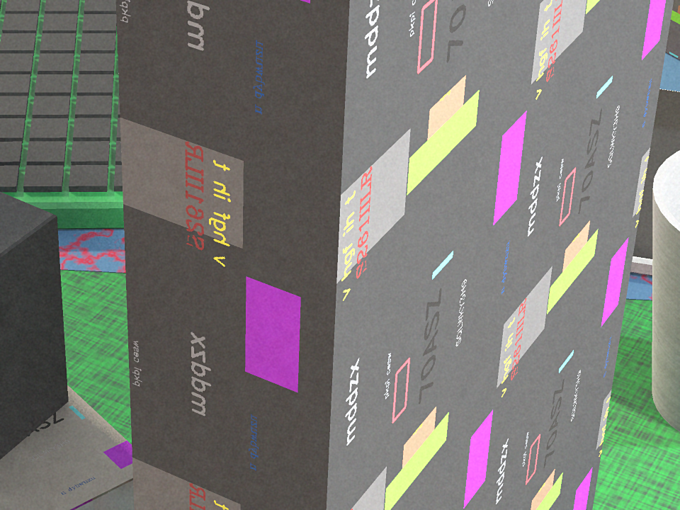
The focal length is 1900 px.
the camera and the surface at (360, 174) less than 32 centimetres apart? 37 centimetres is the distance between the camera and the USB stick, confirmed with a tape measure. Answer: no
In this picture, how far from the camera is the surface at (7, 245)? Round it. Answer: 60 centimetres
